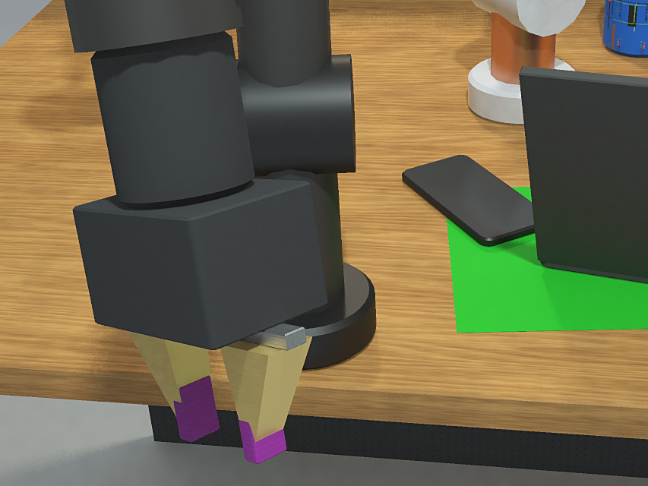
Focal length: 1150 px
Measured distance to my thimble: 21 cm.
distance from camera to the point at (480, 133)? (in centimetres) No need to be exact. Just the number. 112
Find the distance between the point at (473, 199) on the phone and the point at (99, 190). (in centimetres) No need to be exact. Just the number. 34
